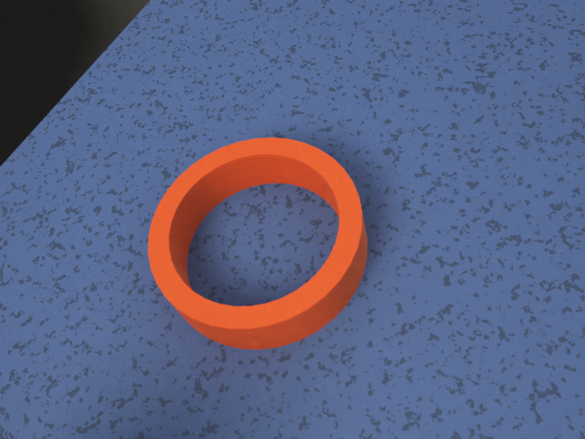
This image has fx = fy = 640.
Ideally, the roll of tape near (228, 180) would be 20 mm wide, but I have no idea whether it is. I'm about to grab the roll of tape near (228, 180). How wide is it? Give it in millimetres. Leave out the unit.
93
